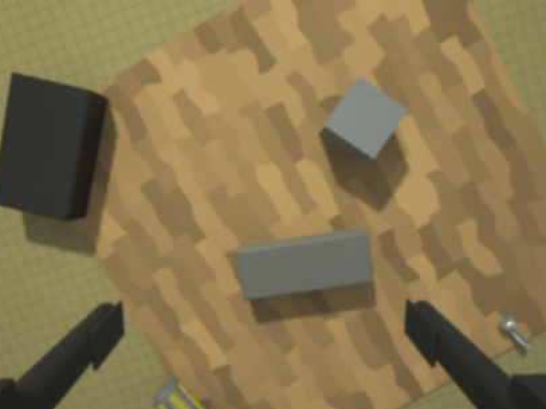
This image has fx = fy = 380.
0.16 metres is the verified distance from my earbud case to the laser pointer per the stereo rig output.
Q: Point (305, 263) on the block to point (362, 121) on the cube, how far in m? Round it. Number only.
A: 0.09
